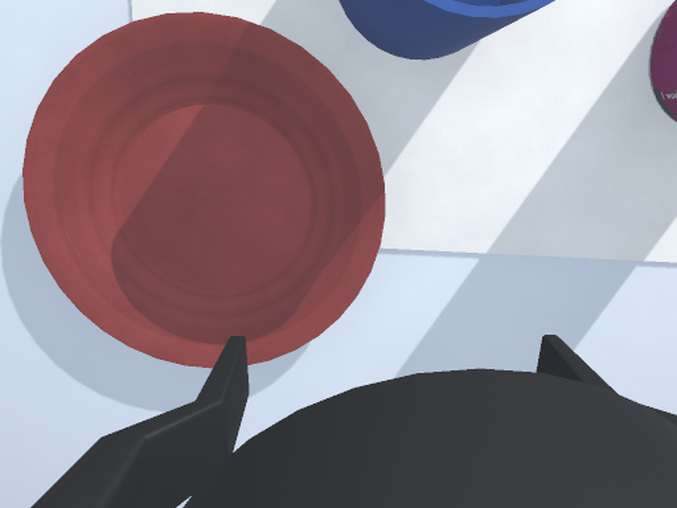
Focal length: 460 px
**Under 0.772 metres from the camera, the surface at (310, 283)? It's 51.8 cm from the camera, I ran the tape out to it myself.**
Yes.

